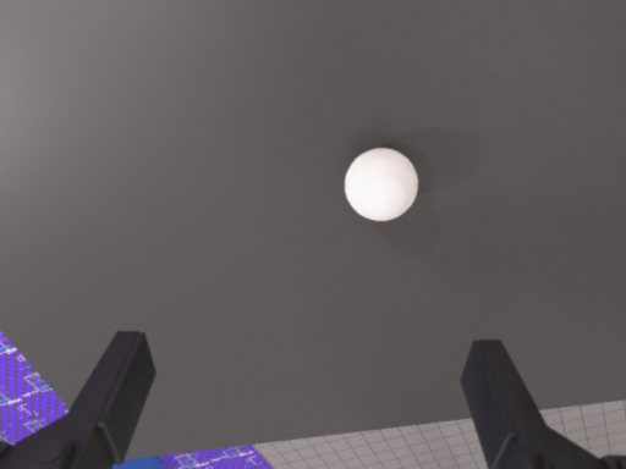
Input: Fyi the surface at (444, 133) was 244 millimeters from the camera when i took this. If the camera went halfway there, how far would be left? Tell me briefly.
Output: That would be 122 millimeters.
